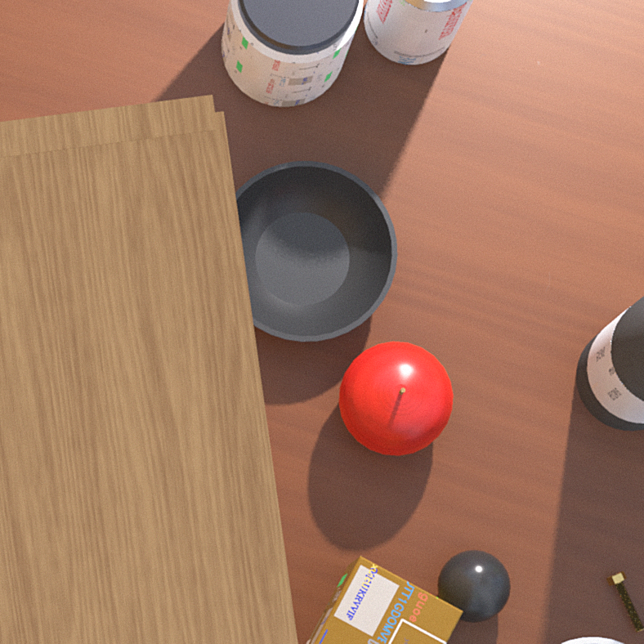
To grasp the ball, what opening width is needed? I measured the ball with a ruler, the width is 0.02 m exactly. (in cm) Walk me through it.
True size ≈ 2.0 cm, as given
There's nothing to calculate: the width is 2.0 cm.
